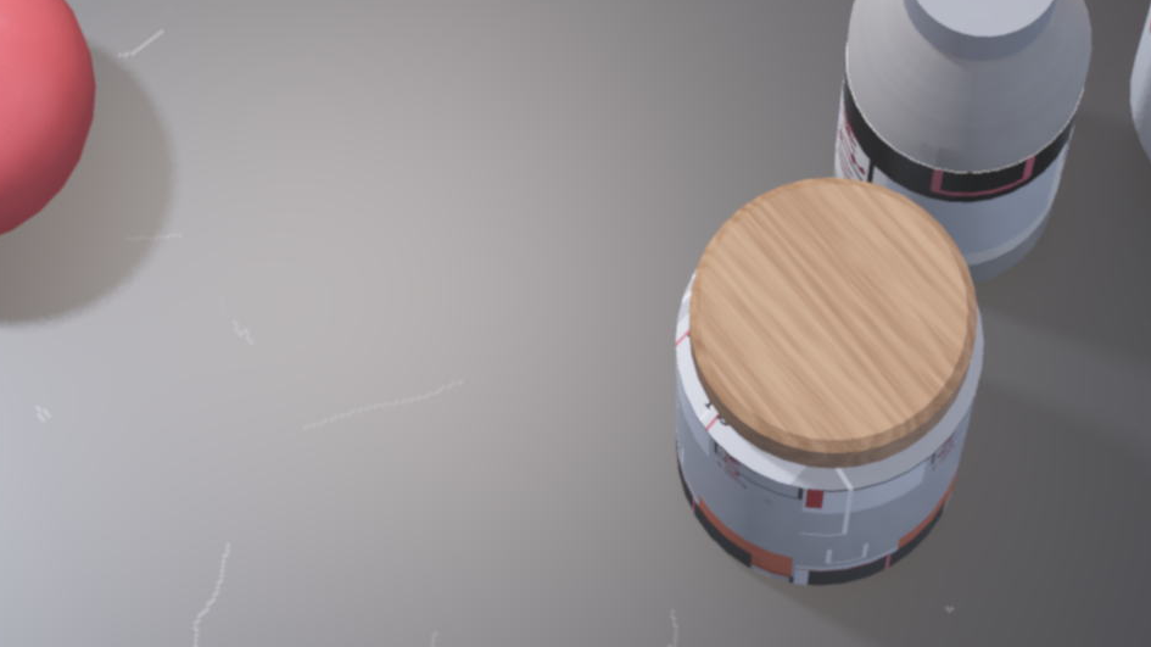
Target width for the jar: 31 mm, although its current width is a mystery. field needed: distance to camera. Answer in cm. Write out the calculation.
Actual size: about 5.9 cm
Edges: (676, 346), (970, 416)
Size in pixels = sqrt((970 - 676)^2 + (416 - 346)^2) = 302 px
Focal length: about 4140 px
Depth = focal length * actual size / size in pixels = 4140 * 5.9 / 302 = 80.9 cm
